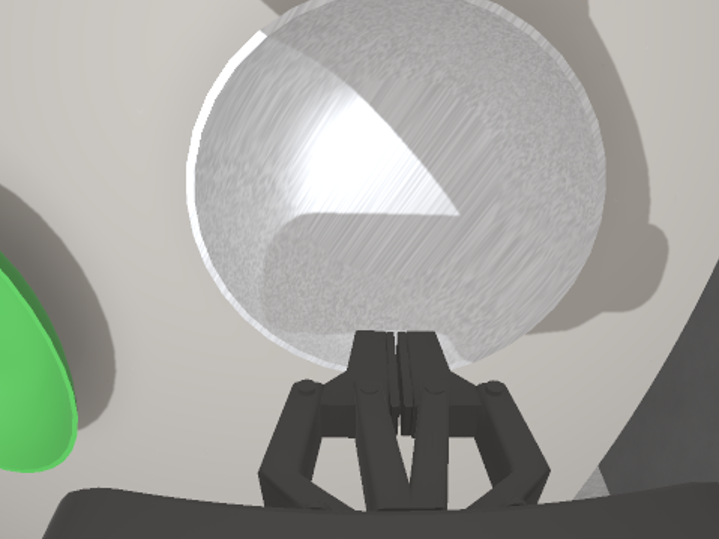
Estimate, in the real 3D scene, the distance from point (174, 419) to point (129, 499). approx 20.5 centimetres
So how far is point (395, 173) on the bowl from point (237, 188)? Straight line: 6 centimetres.
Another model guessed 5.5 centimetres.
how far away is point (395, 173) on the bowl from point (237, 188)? 6 centimetres or so.
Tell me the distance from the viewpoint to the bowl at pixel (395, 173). I'd say 18.7 centimetres.
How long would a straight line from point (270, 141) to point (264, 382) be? It comes to 12.4 centimetres.
